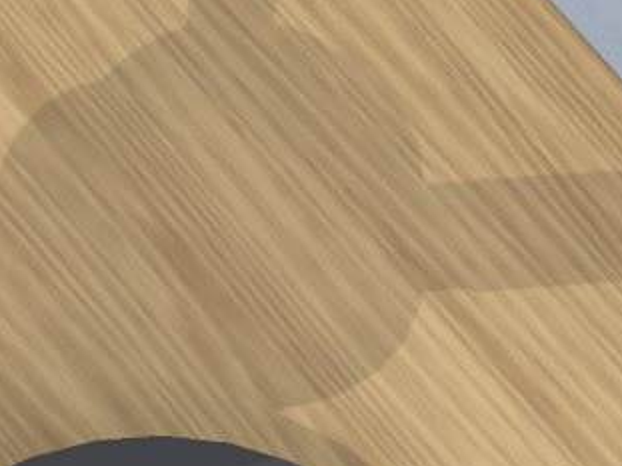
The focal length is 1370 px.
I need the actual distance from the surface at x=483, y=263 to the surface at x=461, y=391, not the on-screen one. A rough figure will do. about 3cm
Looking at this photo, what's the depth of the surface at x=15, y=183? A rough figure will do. about 29cm
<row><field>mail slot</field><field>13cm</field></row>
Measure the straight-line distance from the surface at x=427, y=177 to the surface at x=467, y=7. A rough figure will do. about 4cm
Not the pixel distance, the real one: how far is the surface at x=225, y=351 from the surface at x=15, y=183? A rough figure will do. about 6cm
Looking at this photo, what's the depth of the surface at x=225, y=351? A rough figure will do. about 30cm
